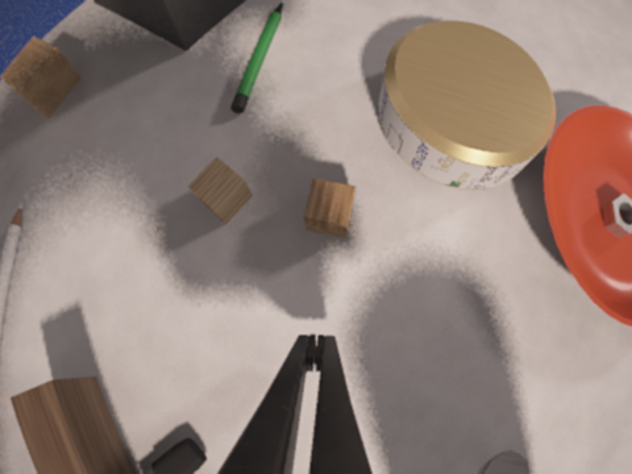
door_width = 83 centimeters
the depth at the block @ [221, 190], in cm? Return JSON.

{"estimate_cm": 16.3}

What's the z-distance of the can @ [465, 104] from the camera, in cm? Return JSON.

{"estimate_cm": 15.1}

